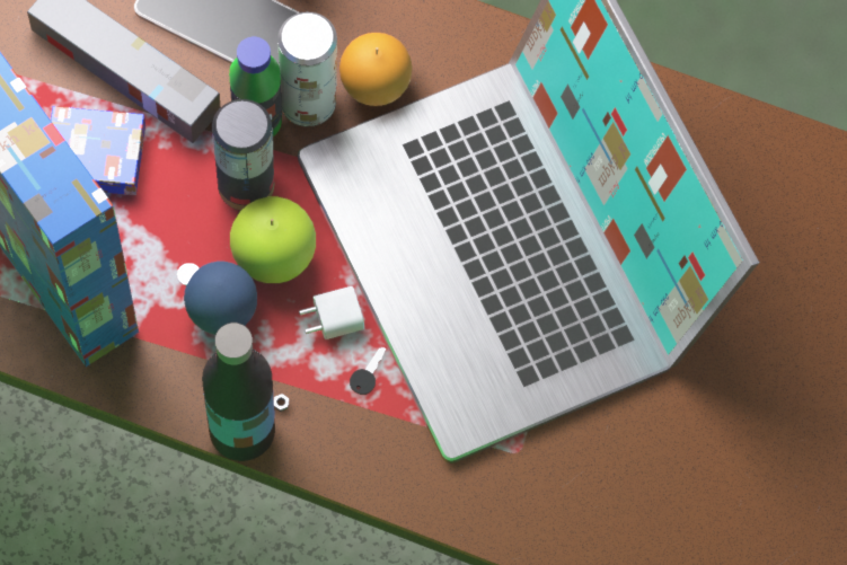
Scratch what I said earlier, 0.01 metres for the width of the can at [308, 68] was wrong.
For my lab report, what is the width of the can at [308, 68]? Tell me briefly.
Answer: Just about 0.05 metres.
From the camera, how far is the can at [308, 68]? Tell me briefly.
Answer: Looks like 2.13 metres.
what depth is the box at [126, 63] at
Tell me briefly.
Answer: Close to 2.23 metres.
